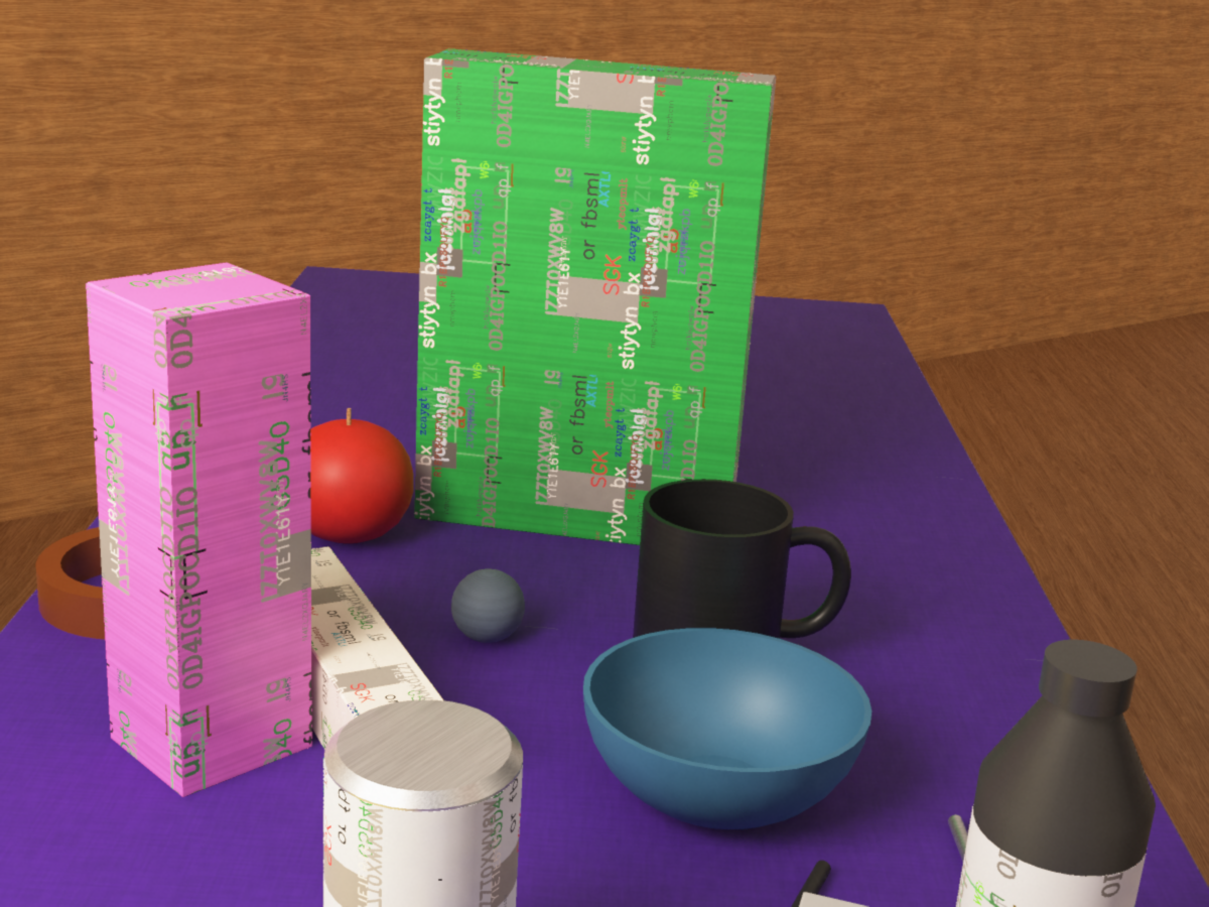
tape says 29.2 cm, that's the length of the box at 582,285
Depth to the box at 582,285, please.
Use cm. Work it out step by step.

Real size = 29.2 cm (as stated)
Opposite edges: (562, 535), (600, 61)
Size in pixels = √((600 − 562)² + (535 − 61)²) = 476 px
Focal length ≈ 1570 px
Depth = focal length × real size ÷ size in pixels = 1570 × 29.2 ÷ 476 = 96.3 cm
